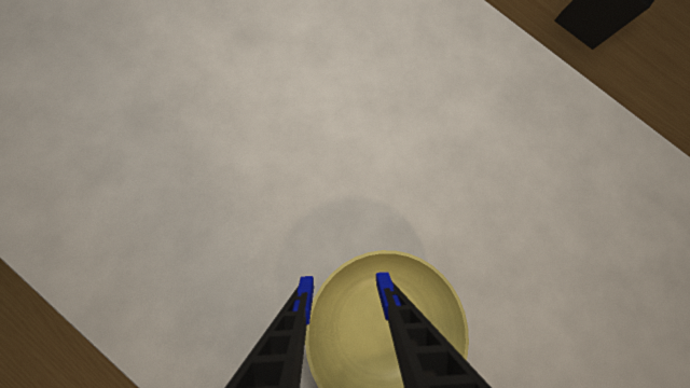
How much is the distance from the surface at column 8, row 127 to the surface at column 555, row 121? A string stretched from the surface at column 8, row 127 to the surface at column 555, row 121 would measure 59.1 cm.
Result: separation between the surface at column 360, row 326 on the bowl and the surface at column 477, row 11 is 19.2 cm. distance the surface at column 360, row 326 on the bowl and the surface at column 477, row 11 The direct distance between the surface at column 360, row 326 on the bowl and the surface at column 477, row 11 works out to 19.2 cm.
